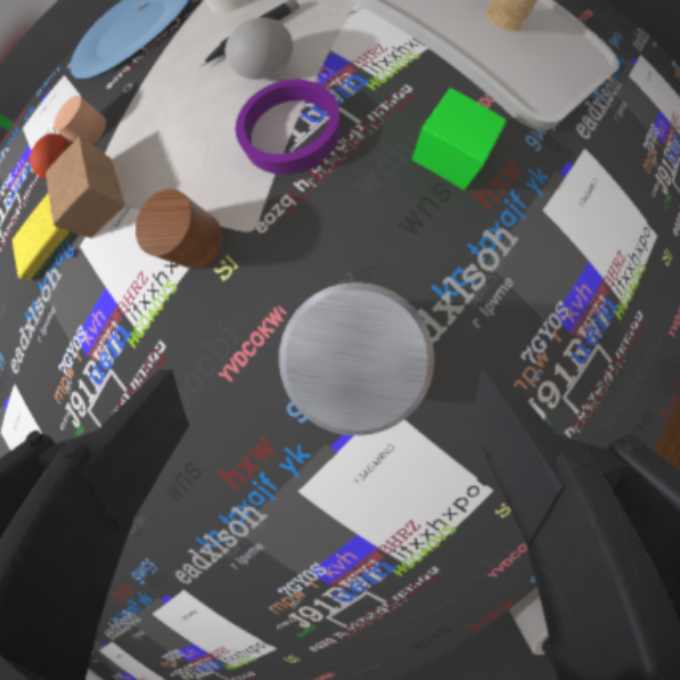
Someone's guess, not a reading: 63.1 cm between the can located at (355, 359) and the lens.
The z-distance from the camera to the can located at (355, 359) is 15 cm.
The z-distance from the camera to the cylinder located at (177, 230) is 20.4 cm.
